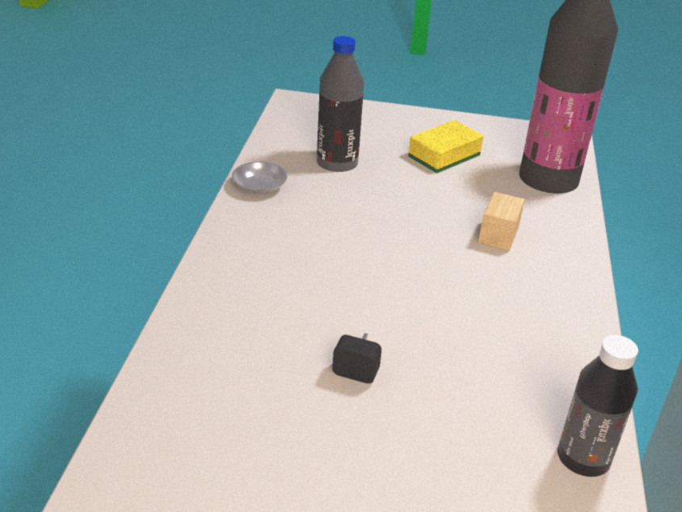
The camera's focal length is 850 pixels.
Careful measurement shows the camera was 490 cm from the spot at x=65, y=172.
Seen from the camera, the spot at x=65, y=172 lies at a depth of 490 cm.
